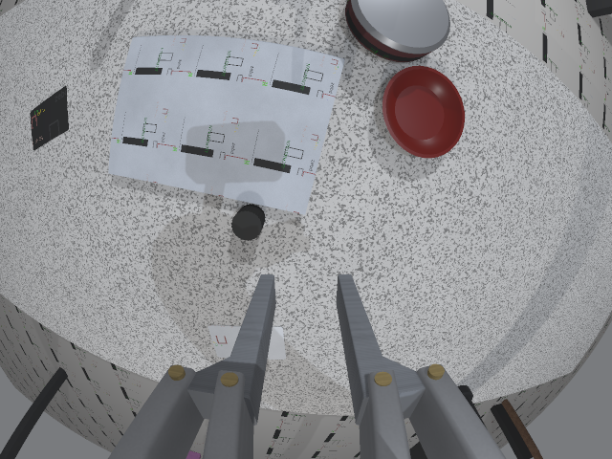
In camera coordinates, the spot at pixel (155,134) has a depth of 18.5 cm.
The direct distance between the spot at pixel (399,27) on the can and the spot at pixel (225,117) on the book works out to 15.3 cm.
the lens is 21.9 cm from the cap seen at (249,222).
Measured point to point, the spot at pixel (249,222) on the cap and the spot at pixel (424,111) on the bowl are 19.3 cm apart.
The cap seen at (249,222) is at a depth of 21.9 cm.
